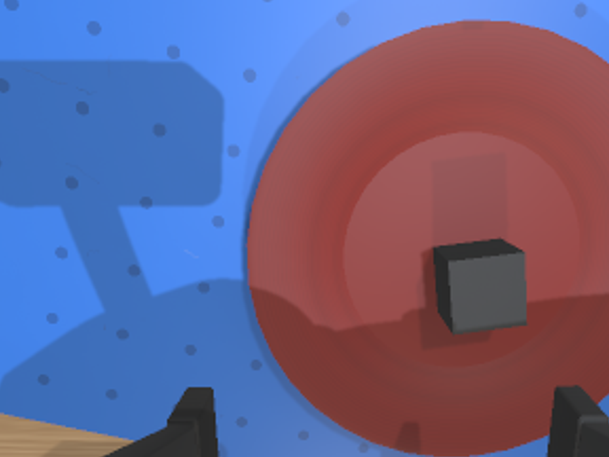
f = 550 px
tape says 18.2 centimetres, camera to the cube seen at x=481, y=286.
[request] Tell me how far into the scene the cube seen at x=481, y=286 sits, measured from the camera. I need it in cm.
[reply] 18.2
